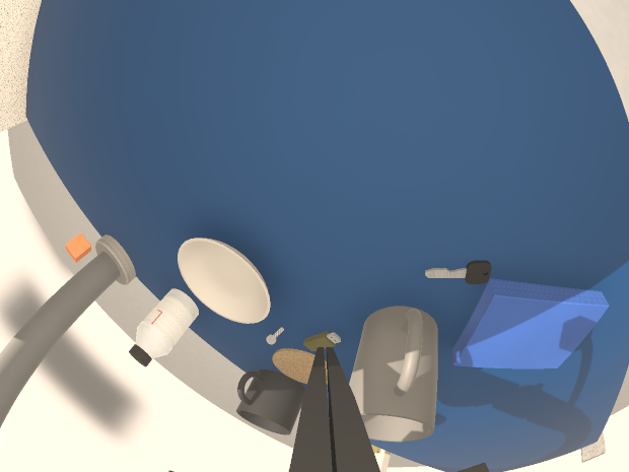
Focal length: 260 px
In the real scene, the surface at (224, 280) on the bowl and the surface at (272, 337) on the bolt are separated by 3.5 inches, point to point.
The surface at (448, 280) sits 7.4 inches from the camera.
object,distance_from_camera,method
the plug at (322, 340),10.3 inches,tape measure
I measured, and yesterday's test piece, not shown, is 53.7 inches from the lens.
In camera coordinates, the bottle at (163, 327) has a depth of 10.9 inches.
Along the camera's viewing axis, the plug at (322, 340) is 10.3 inches out.
